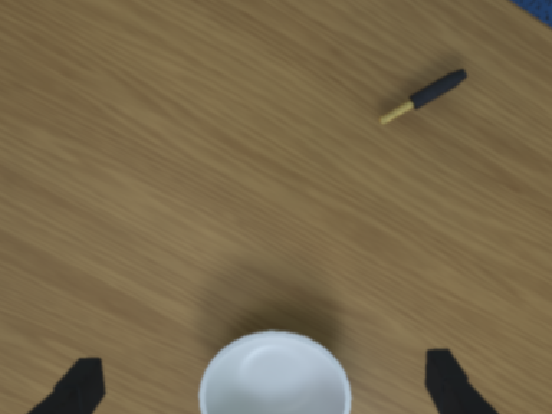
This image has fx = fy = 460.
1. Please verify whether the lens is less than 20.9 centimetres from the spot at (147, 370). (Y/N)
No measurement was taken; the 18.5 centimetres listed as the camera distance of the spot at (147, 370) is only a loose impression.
N
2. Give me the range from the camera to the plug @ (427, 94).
22.1 centimetres
